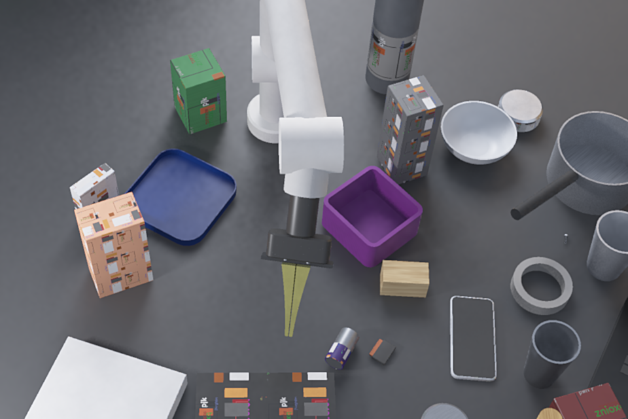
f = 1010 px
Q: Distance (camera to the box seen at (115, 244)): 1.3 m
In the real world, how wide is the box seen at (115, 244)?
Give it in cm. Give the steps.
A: Depth ≈ 130.0 cm (as stated)
Edges: (86, 254), (146, 235)
Size in pixels = √((146 − 86)² + (254 − 235)²) = 63 px
Actual size = depth × size in pixels ÷ focal length = 130.0 × 63 ÷ 1010 = 8.1 cm
